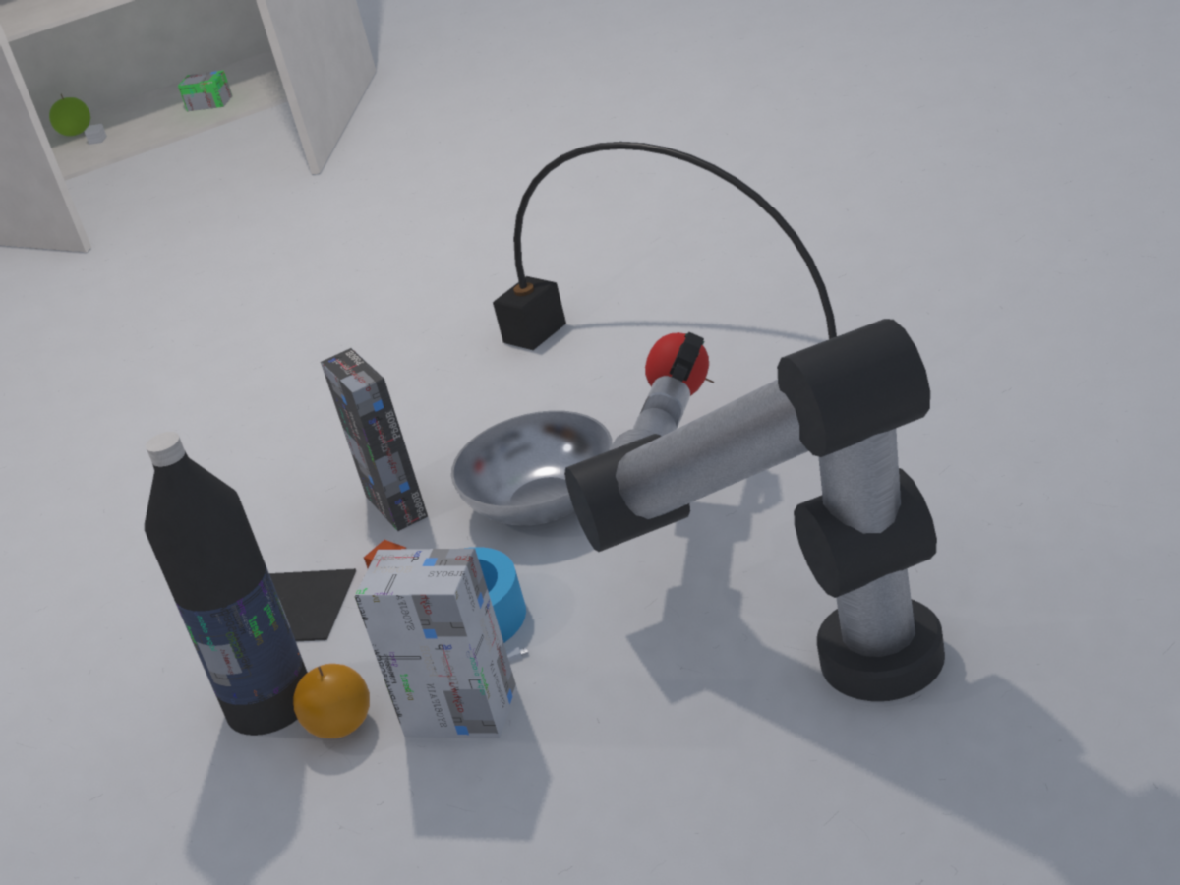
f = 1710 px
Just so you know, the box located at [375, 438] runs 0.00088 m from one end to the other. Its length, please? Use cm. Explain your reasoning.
0.00088 m can't be right, so I'll go by the picture.
Depth ≈ 182.9 cm
Endpoints: (345, 350), (405, 527)
Size in the image = √((405 − 345)² + (527 − 350)²) = 187 px
True size = depth × size in the image ÷ focal length = 182.9 × 187 ÷ 1710 = 20.0 cm
